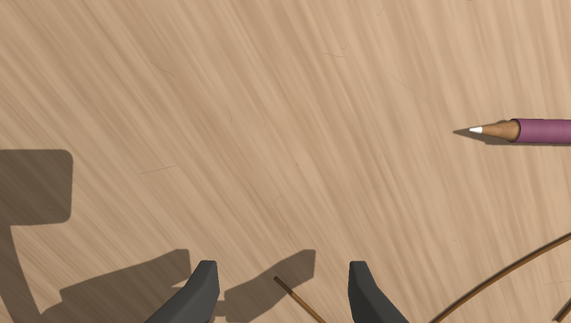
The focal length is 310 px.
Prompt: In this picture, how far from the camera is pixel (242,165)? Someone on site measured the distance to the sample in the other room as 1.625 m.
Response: 0.181 m

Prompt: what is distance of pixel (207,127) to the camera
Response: 0.174 m

